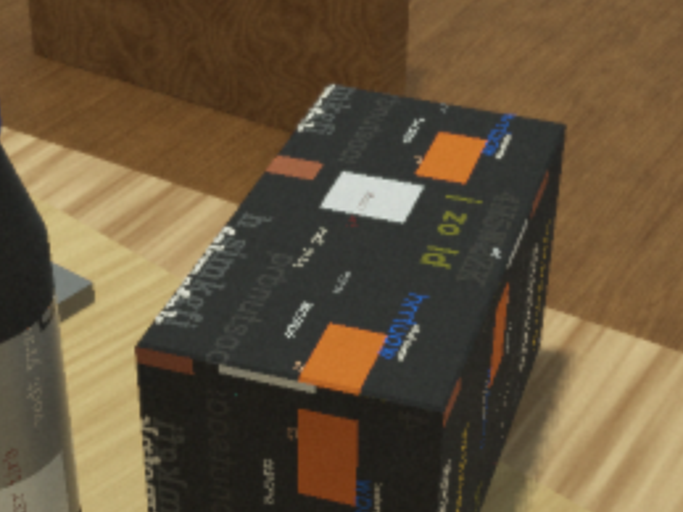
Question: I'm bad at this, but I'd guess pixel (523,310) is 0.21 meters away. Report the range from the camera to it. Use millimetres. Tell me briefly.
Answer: 363 mm.

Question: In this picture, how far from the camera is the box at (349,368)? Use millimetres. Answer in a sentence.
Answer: I'd estimate 288 mm.

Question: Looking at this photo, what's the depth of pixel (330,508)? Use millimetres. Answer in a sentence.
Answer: The camera is 301 mm from pixel (330,508).

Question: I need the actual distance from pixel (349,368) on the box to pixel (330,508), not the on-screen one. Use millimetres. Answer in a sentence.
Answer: I get 33 mm.

